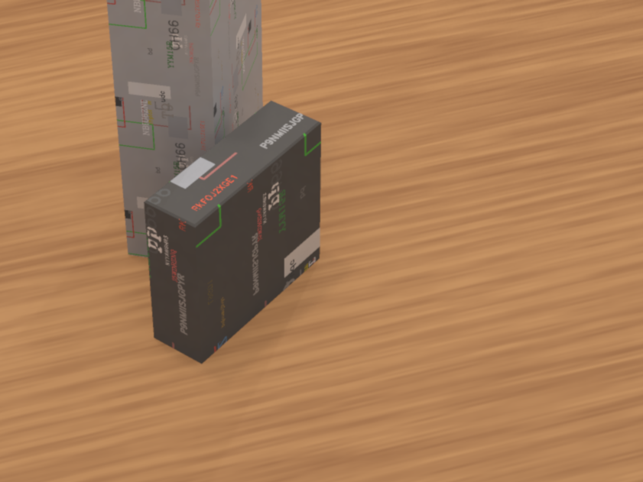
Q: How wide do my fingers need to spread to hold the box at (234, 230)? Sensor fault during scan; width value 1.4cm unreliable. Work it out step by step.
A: Depth: about 76.5 cm
Edge pixels: (151, 302), (320, 150)
Size in the image = sqrt((320 - 151)^2 + (302 - 150)^2) = 227 px
Focal length: about 1820 px
True size = depth * size in the image / focal length = 76.5 * 227 / 1820 = 9.5 cm
